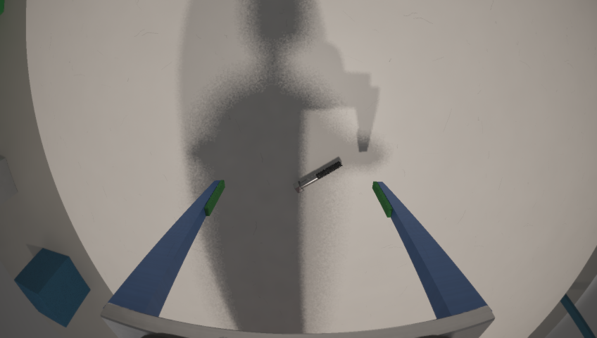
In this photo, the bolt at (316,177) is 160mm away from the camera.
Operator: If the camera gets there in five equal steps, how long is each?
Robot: That would be 32mm.
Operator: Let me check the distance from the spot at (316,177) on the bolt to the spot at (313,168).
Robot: 7mm
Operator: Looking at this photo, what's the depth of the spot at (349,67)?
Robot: 137mm.
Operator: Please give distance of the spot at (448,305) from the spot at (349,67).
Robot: I get 127mm.
